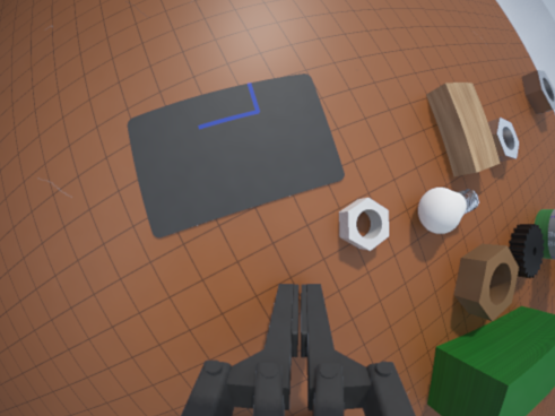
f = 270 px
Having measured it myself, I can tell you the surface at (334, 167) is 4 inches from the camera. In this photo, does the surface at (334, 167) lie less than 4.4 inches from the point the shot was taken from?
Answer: yes
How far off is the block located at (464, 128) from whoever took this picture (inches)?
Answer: 3.9 inches
